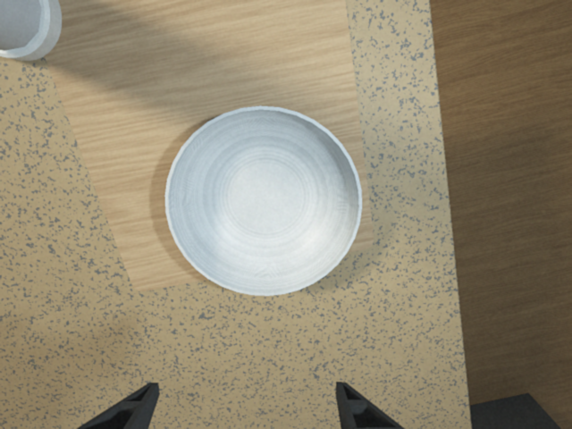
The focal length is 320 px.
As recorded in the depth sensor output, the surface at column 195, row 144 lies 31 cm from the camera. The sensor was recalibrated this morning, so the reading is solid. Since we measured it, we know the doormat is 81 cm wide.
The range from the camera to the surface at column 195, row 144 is 31 cm.
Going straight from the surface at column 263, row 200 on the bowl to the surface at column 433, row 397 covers 38 cm.
